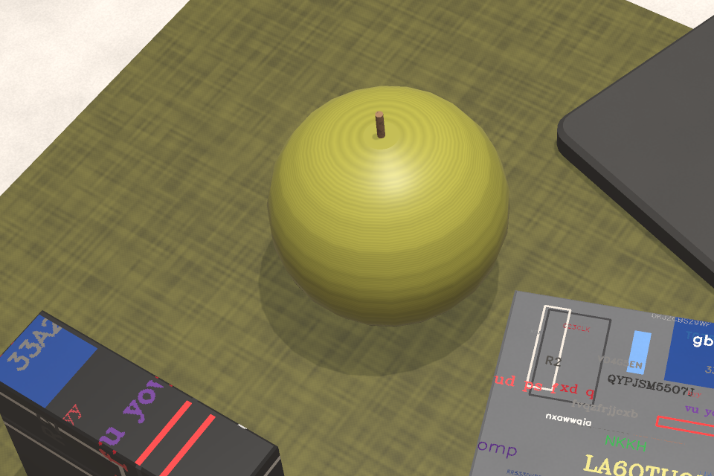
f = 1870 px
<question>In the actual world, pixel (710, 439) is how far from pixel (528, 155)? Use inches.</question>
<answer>7 in</answer>
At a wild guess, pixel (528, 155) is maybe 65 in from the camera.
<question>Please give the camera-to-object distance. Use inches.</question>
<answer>26.2 in</answer>
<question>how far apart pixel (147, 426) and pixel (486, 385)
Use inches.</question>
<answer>5.2 in</answer>
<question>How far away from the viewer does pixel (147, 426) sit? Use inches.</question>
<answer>20.7 in</answer>
